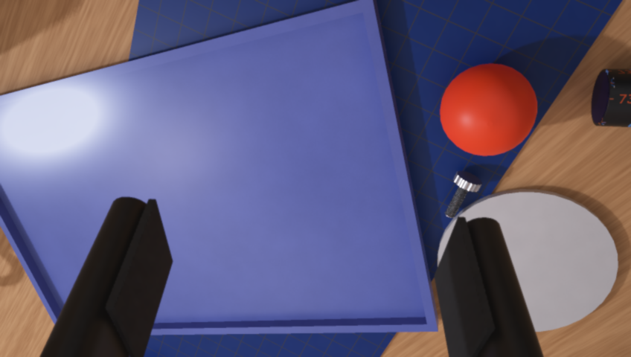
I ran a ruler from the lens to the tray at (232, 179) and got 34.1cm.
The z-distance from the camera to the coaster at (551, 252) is 29.6cm.
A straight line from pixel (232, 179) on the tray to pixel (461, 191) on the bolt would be 16.1cm long.
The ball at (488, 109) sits 22.9cm from the camera.
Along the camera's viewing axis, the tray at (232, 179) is 34.1cm out.
